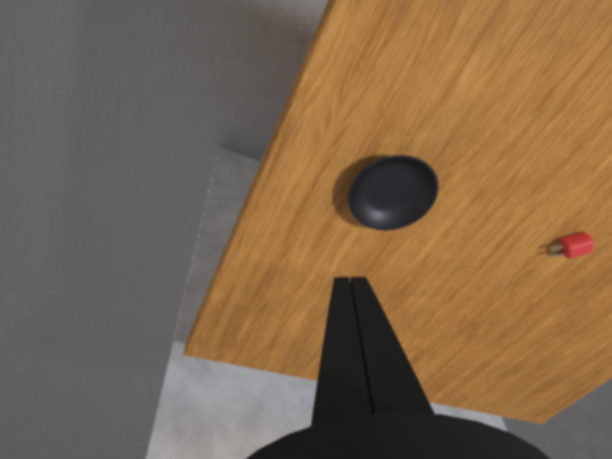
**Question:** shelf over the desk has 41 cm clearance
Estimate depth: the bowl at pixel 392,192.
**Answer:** around 47.8 cm

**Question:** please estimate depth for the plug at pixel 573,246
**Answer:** around 52.3 cm

